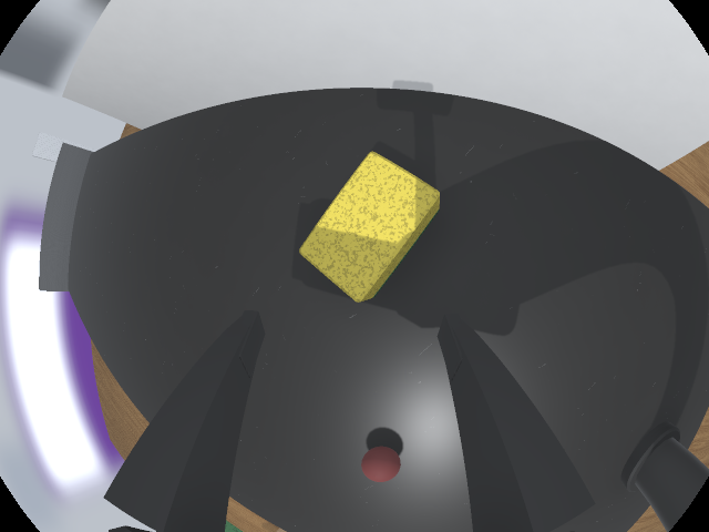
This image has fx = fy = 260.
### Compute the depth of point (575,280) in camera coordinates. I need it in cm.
14.8

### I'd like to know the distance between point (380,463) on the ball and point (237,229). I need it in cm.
25.3

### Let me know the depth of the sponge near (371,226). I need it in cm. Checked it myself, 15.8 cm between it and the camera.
15.8

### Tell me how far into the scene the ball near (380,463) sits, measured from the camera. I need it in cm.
15.9

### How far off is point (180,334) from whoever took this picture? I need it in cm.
27.1

